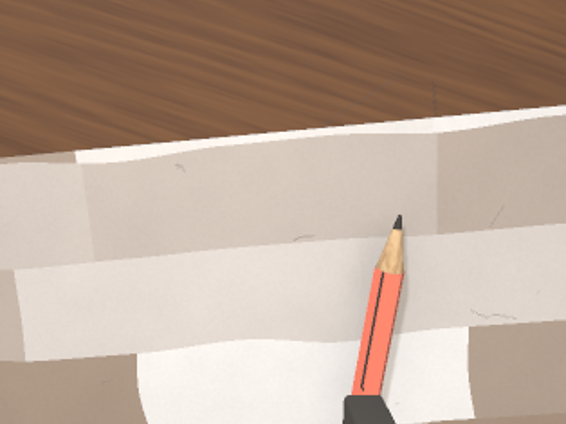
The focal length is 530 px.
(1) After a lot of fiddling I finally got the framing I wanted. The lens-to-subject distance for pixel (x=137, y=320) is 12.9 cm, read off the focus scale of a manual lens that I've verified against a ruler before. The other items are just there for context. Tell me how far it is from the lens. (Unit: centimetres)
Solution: 12.9 cm.
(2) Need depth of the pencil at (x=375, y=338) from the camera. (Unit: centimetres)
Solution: 12.9 cm.
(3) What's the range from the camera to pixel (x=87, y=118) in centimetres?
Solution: 11.5 cm.
